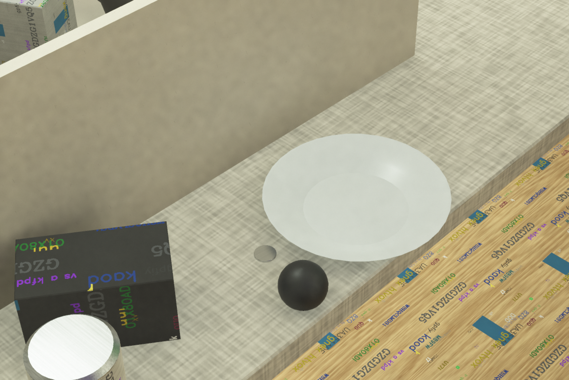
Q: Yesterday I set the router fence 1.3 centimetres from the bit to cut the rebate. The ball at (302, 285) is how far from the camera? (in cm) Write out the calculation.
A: Physical size ≈ 4.2 cm
Opposite edges: (277, 285), (328, 285)
Size in the image = 328 − 277 = 51 px
Focal length ≈ 1110 px
Distance from the camera = focal length × physical size / size in the image = 1110 × 4.2 / 51 = 91.4 cm
